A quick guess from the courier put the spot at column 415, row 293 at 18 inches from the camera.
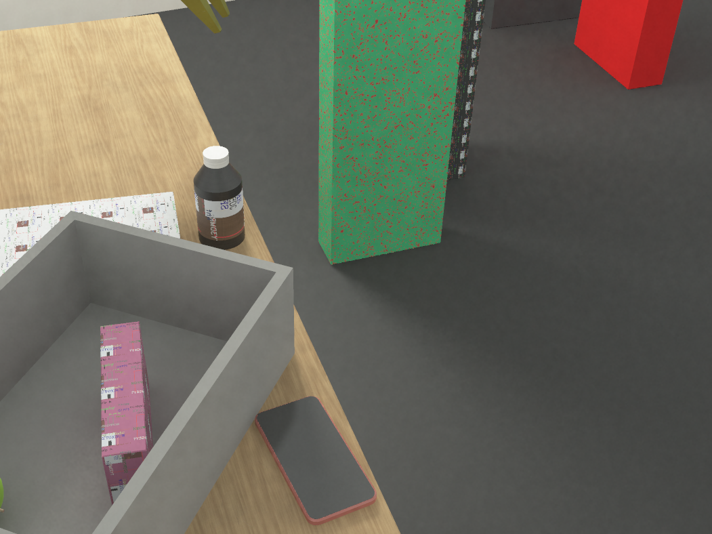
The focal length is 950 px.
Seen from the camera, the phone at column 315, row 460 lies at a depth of 35.9 inches.
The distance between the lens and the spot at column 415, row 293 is 89.6 inches.
